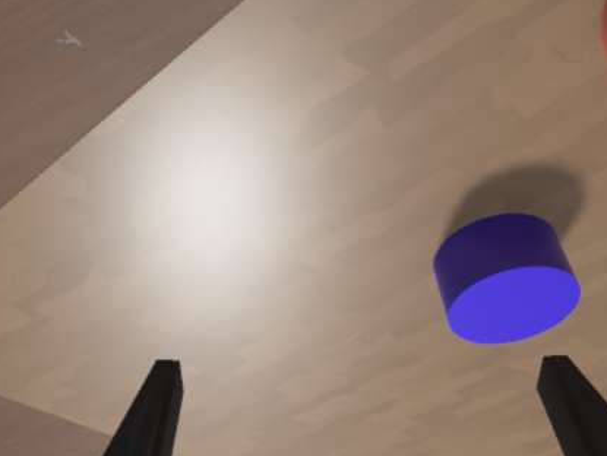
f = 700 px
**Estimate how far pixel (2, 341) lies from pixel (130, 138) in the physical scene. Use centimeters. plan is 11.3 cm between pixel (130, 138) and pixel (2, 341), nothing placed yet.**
about 10.8 cm

